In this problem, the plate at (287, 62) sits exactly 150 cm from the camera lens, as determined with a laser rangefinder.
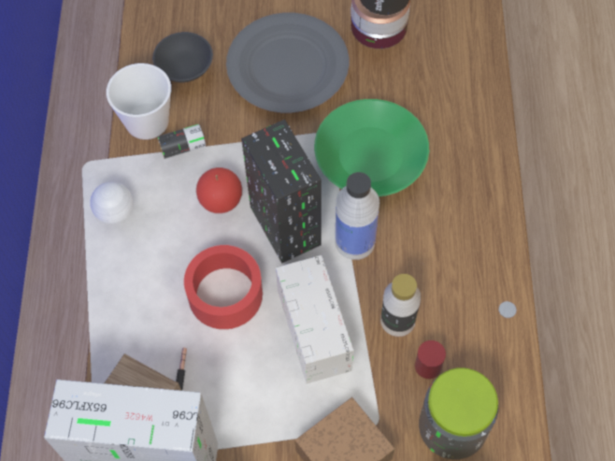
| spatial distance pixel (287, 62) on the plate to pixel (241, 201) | 24.1 cm |
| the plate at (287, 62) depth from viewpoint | 150 cm |
